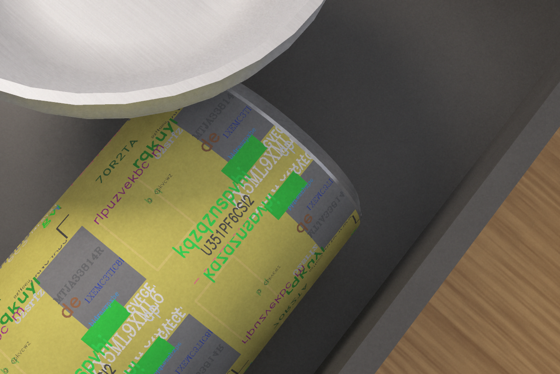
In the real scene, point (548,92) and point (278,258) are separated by 0.088 m, point to point.
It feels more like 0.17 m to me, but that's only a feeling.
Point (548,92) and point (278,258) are 0.088 m apart.
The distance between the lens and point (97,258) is 0.205 m.
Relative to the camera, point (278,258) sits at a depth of 0.215 m.
